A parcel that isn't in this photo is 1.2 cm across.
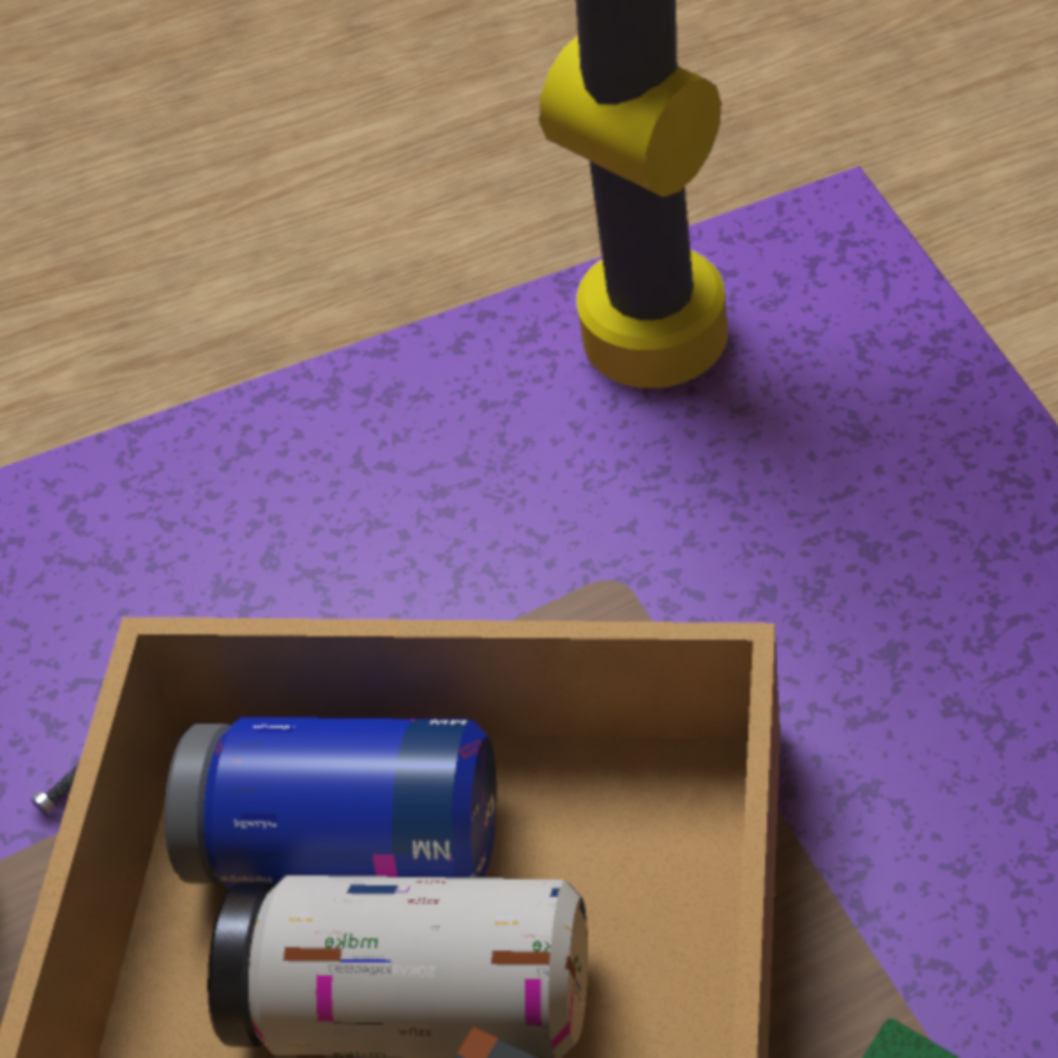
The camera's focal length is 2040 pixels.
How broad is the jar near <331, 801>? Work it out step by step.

Depth ≈ 77.6 cm
Edge pixels: (330, 719), (330, 875)
Span in the image = 875 - 719 = 156 px
Actual span = depth × span in the image / focal length = 77.6 × 156 / 2040 = 5.9 cm
